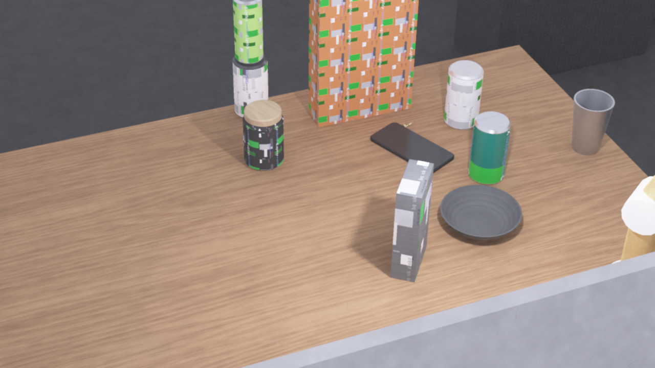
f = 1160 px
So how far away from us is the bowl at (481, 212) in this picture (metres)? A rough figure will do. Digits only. 2
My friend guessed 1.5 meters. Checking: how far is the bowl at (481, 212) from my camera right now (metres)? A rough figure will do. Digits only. 2
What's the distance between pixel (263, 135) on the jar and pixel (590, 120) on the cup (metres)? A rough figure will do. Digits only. 0.6
